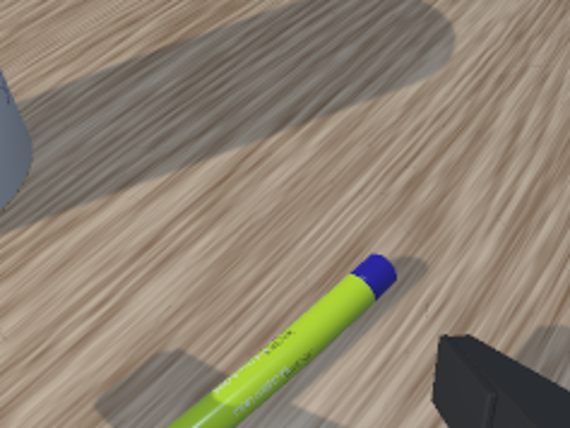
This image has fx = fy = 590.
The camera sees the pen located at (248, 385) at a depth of 12.7 centimetres.
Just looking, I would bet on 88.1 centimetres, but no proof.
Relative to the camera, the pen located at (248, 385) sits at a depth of 12.7 centimetres.
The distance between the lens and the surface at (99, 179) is 18.4 centimetres.
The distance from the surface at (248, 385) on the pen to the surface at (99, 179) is 9.1 centimetres.
